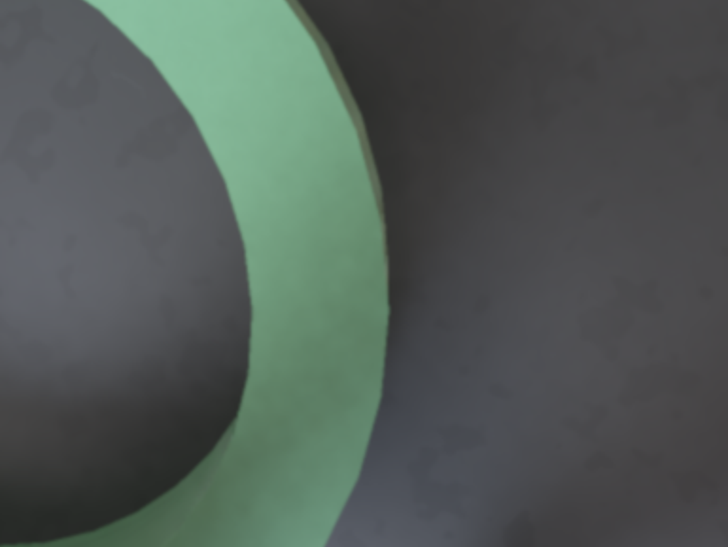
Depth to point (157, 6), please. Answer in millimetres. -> Around 99 mm
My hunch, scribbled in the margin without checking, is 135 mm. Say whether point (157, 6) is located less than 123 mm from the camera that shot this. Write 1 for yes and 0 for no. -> 1
